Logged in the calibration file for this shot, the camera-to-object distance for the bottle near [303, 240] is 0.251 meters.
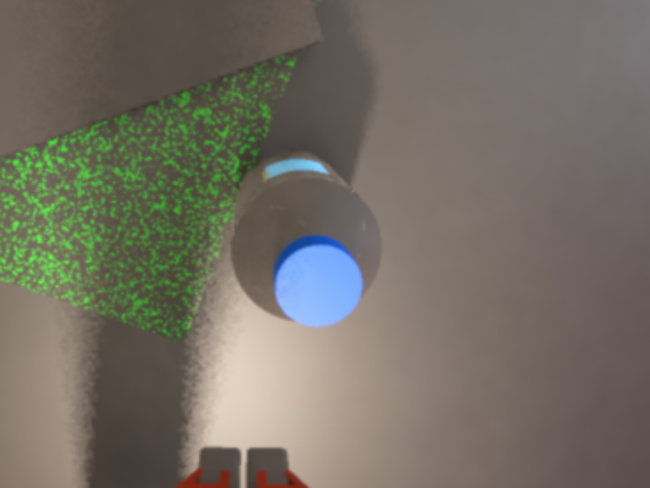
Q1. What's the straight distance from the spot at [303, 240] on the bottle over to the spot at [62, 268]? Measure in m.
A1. 0.234 meters

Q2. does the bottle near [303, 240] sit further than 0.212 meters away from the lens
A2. yes

